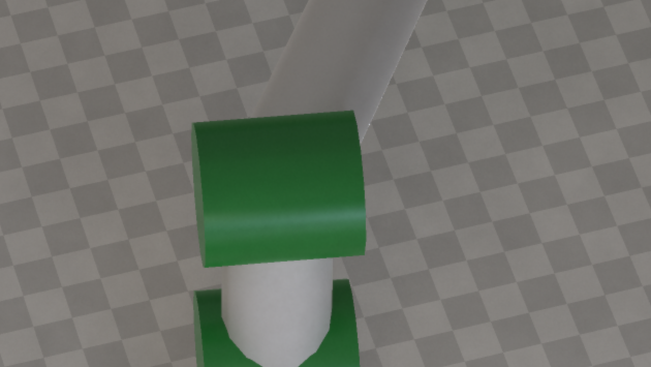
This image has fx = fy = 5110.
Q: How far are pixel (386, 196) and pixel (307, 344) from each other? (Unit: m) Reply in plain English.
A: 0.38m or so.
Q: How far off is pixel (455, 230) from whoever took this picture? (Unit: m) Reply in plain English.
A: Close to 3.32m.
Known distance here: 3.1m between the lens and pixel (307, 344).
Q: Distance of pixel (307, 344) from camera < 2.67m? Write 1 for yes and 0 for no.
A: 0
